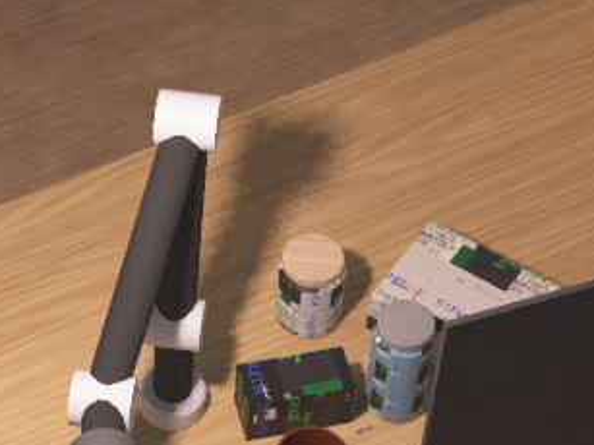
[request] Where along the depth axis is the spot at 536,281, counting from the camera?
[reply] Relative to the camera, the spot at 536,281 sits at a depth of 2.65 m.
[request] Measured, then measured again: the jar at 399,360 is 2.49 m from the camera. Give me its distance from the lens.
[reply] The distance between the lens and the jar at 399,360 is 2.49 m.
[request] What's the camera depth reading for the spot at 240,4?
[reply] The scene depth at the spot at 240,4 is 3.97 m.
